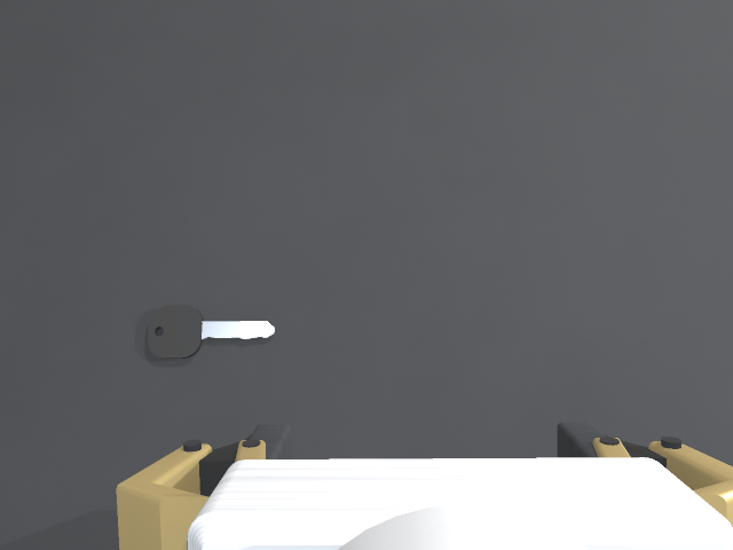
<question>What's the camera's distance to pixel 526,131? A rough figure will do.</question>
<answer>Roughly 26 centimetres</answer>
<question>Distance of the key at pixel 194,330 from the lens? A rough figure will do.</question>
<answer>Roughly 24 centimetres</answer>
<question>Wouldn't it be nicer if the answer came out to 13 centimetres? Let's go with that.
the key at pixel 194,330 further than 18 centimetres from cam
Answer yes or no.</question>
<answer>Yes</answer>
